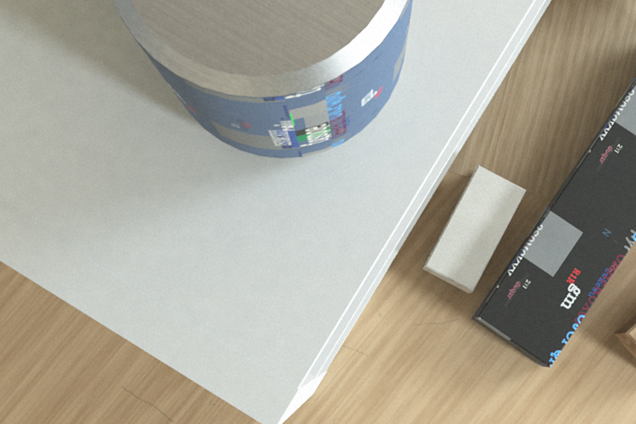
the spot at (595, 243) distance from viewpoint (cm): 71.2
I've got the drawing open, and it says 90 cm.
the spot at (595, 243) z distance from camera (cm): 90
